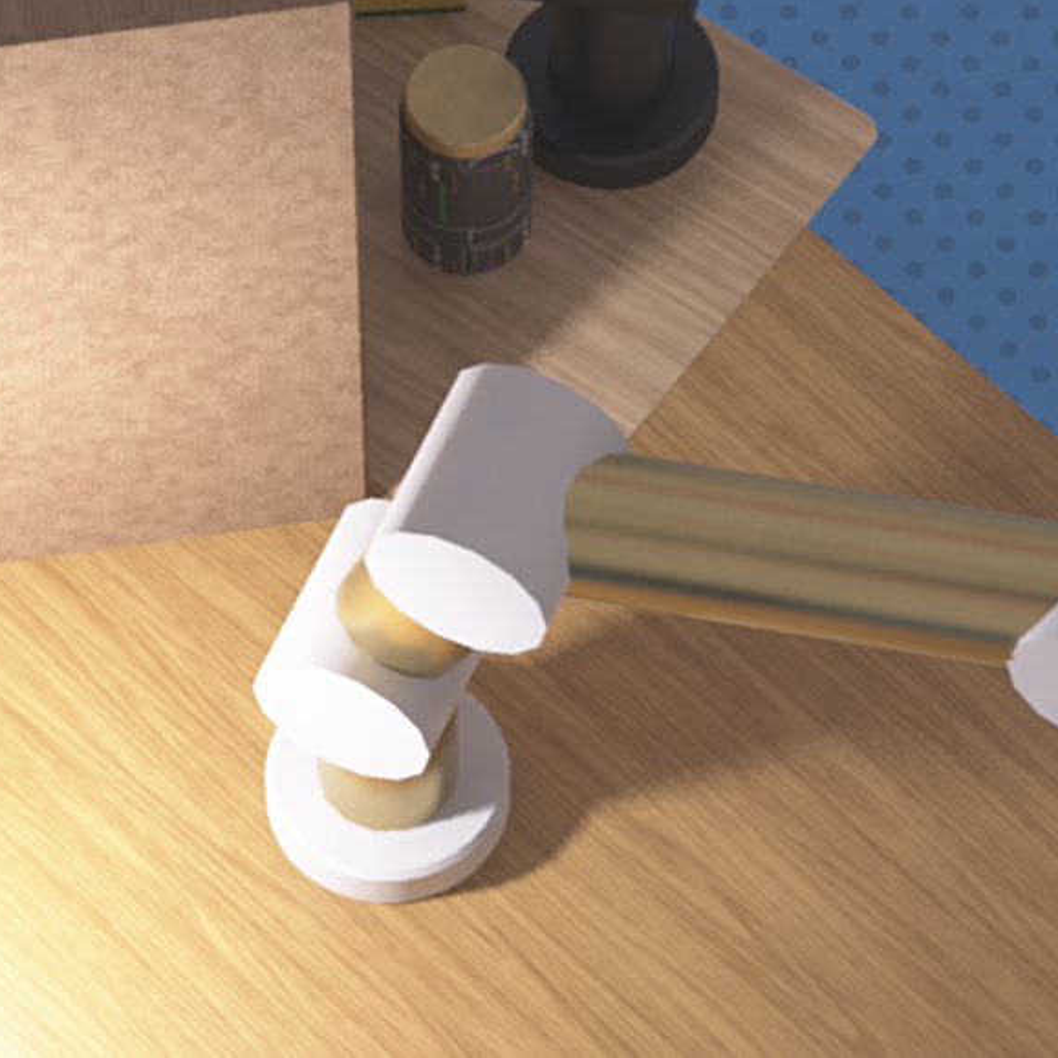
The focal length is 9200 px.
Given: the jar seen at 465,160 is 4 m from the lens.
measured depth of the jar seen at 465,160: 4 m
